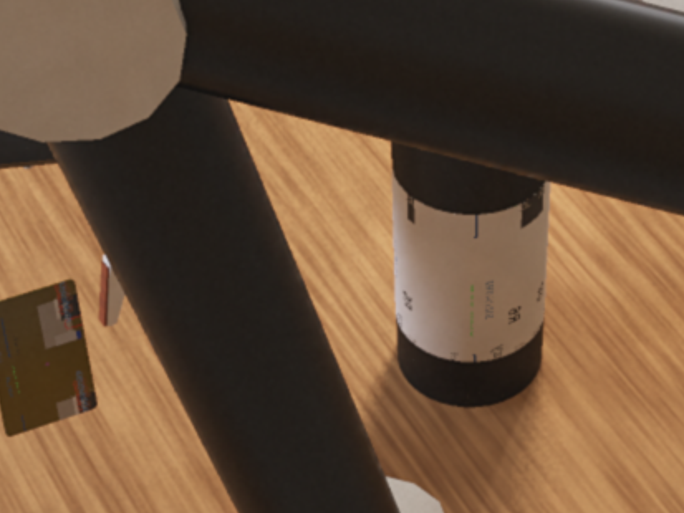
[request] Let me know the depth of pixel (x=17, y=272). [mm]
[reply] The depth is 1260 mm.
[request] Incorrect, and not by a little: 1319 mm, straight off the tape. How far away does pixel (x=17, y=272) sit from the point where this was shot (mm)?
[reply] The camera is 1319 mm from pixel (x=17, y=272).
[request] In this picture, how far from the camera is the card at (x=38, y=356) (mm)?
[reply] The camera is 1135 mm from the card at (x=38, y=356).
